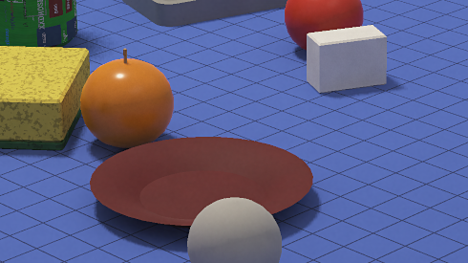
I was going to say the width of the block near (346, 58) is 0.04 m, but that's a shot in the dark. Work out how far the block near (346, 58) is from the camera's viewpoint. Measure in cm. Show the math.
Actual size ≈ 6.0 cm
Opposite edges: (306, 64), (386, 54)
Size in the image = √((386 - 306)² + (64 - 54)²) = 81 px
Focal length ≈ 2050 px
Depth = focal length × actual size / size in the image = 2050 × 6.0 / 81 = 151.9 cm
